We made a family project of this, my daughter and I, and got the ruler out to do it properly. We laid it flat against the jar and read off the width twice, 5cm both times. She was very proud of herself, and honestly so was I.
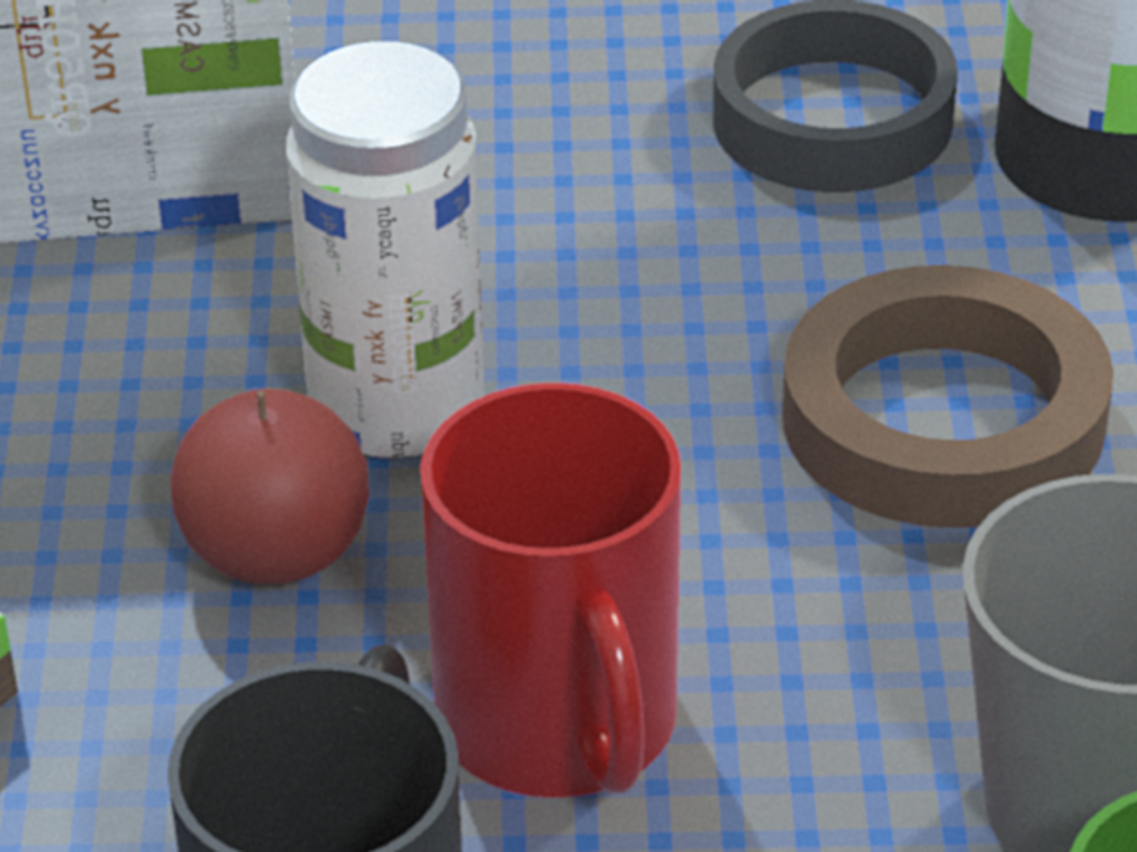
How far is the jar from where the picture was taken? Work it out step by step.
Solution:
Real size: about 5.0 cm, as given
Opposite edges: (296, 253), (478, 245)
Size in pixels = sqrt((478 - 296)^2 + (253 - 245)^2) = 182 px
Focal length: about 3370 px
Distance = focal length * real size / size in pixels = 3370 * 5.0 / 182 = 92.6 cm
